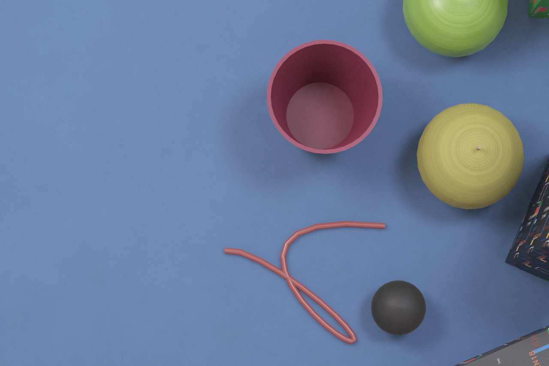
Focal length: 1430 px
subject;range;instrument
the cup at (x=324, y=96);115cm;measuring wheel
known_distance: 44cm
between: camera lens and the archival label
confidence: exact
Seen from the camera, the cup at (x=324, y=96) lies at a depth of 115cm.
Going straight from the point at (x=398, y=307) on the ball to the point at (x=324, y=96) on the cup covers 18cm.
